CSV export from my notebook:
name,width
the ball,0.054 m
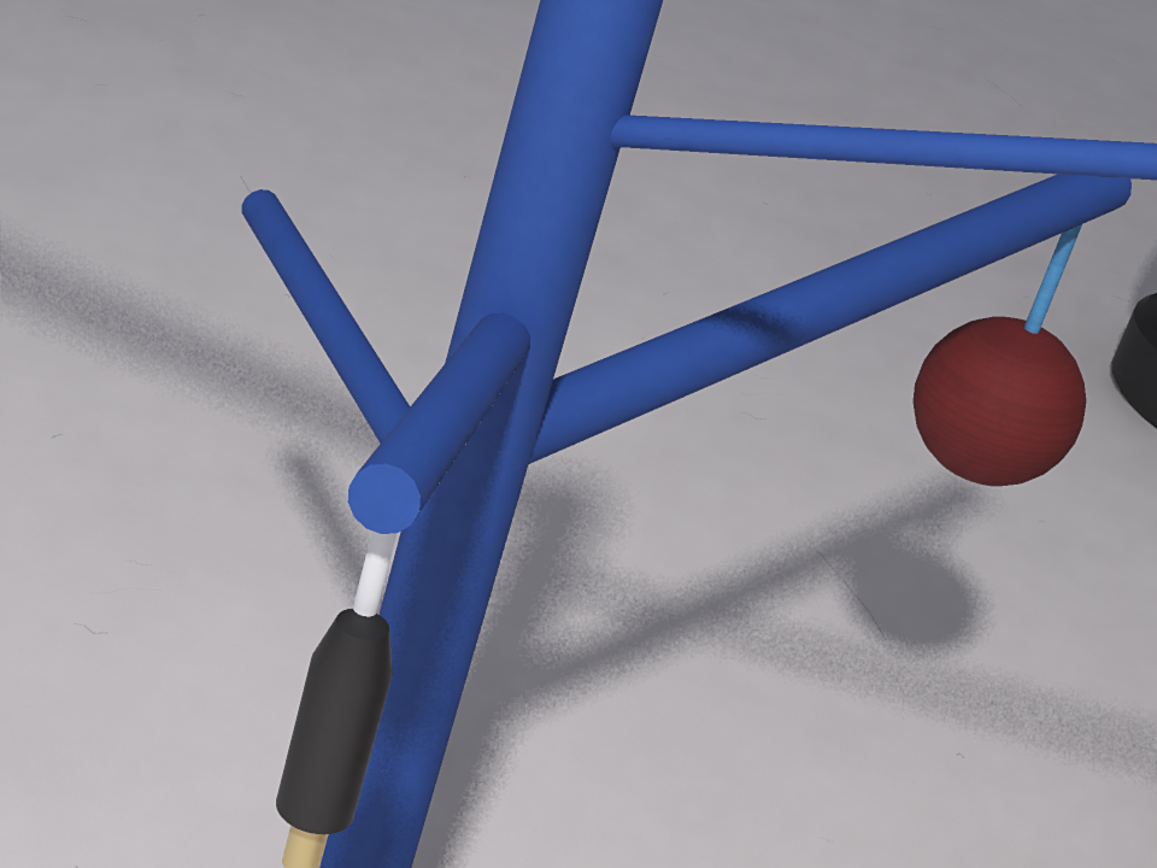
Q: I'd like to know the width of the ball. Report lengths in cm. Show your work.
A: Actual span ~ 5.4 cm, as given
So the width is 5.4 cm.
